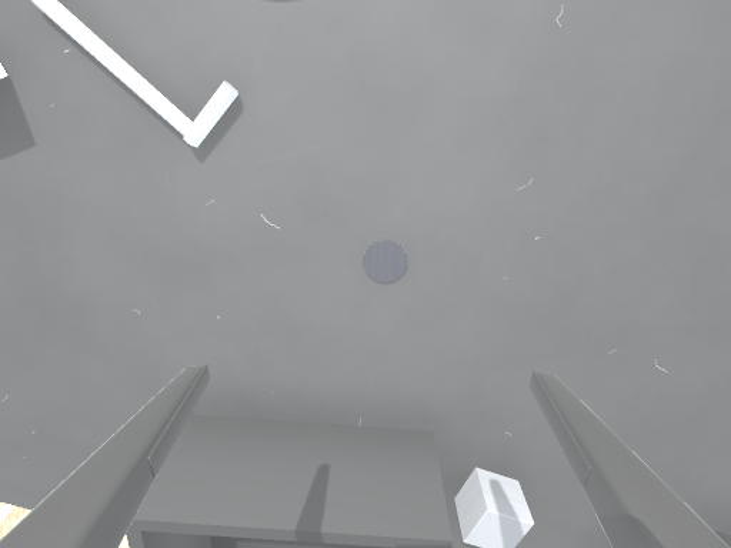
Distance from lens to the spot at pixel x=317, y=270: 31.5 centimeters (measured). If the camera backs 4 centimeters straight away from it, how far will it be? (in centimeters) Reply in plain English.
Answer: Going by the figure you gave, it's 35.5 centimeters.
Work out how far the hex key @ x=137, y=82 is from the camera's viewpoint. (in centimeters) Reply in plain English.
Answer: 25.7 centimeters.
